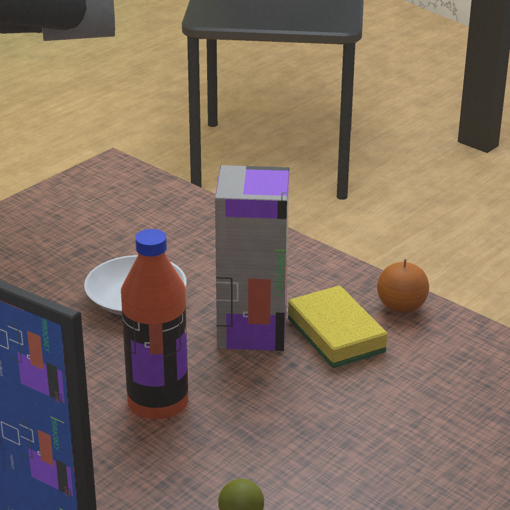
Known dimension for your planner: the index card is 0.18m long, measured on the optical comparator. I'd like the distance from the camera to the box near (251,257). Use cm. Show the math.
Actual size ~ 20.4 cm
Edges: (248, 349), (252, 166)
Apparent size = sqrt((252 - 248)**2 + (349 - 166)**2) = 183 px
Focal length ~ 1320 px
Distance = focal length * actual size / apparent size = 1320 * 20.4 / 183 = 147.1 cm
